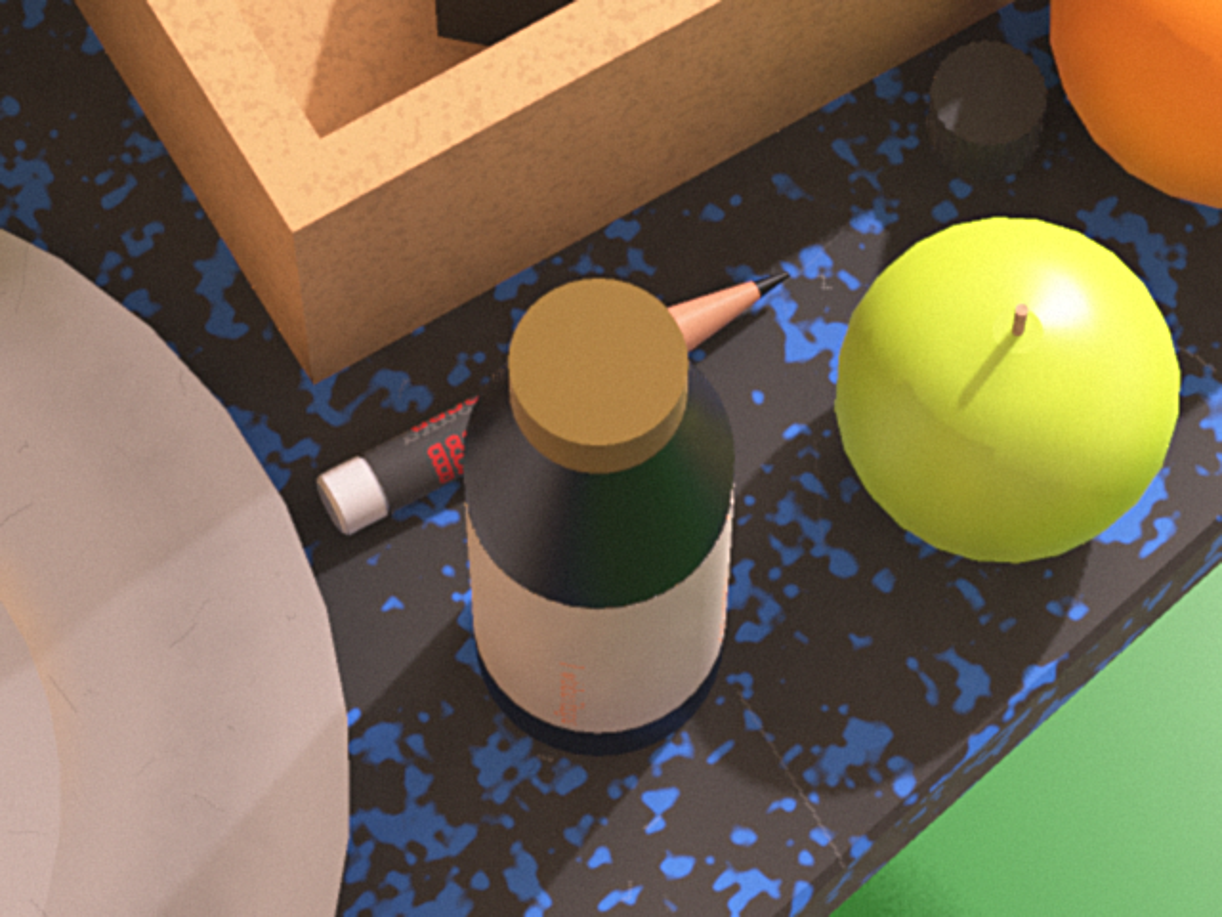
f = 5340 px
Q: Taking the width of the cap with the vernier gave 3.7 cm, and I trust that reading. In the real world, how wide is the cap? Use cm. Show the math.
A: Physical size ≈ 3.7 cm (as stated)
There's nothing to calculate: the width is 3.7 cm.
